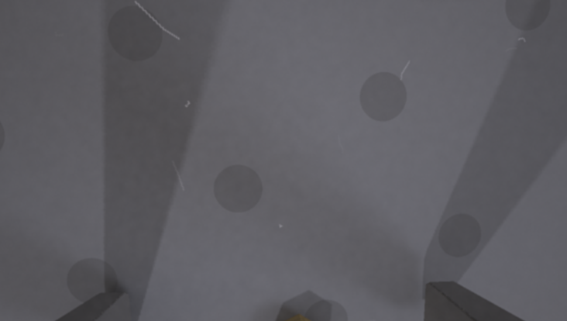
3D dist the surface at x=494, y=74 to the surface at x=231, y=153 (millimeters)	85
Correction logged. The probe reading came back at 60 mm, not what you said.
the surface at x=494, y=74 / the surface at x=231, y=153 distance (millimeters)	60
